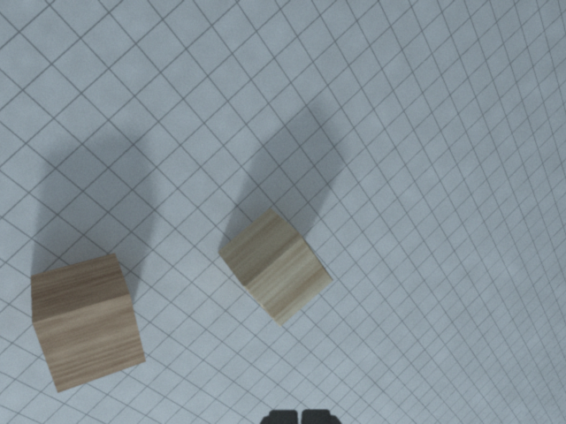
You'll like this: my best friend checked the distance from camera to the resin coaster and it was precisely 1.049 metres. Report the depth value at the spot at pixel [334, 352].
0.297 metres
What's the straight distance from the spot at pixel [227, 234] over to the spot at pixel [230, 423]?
0.124 metres
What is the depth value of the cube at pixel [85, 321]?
0.175 metres
